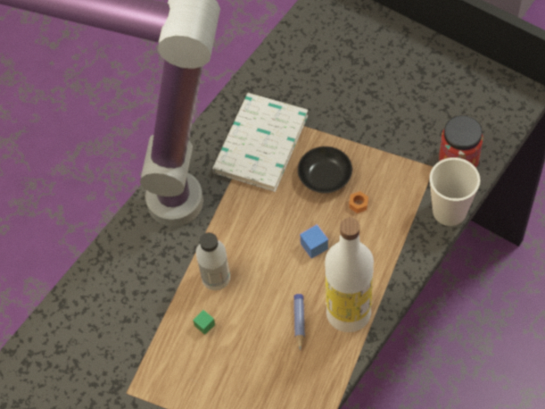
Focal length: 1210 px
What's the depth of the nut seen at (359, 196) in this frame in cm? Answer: It's 216 cm away.
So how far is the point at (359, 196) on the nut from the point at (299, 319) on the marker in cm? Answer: Somewhere around 26 cm.
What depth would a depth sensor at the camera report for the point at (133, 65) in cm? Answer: Depth: 311 cm.
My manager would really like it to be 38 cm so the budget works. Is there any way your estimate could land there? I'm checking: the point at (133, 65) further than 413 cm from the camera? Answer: No
